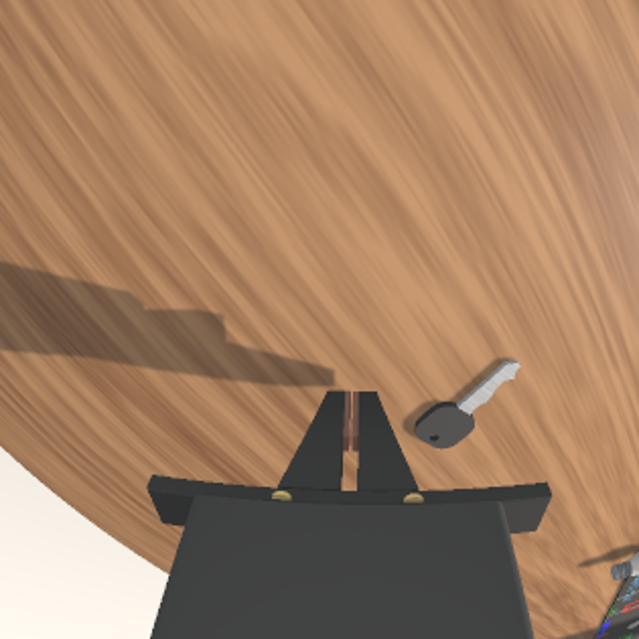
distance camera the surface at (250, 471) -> around 20.7 cm
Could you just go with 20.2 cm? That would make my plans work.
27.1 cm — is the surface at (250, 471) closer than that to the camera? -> yes
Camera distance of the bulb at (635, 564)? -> around 24.3 cm
